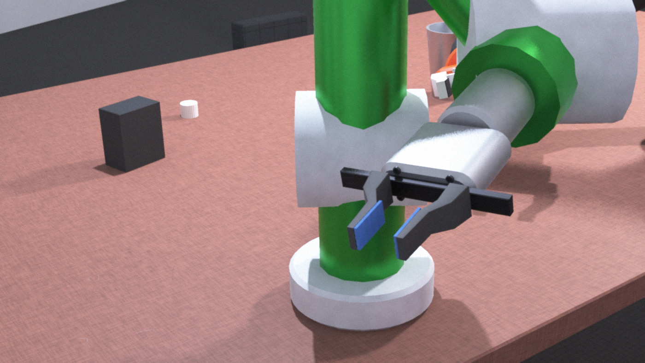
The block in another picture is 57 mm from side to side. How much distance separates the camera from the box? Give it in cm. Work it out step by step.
Real size ≈ 7.4 cm
Opposite edges: (102, 138), (162, 130)
Size in pixels = √((162 − 102)² + (138 − 130)²) = 61 px
Focal length ≈ 880 px
Distance = focal length × real size / size in pixels = 880 × 7.4 / 61 = 106.8 cm
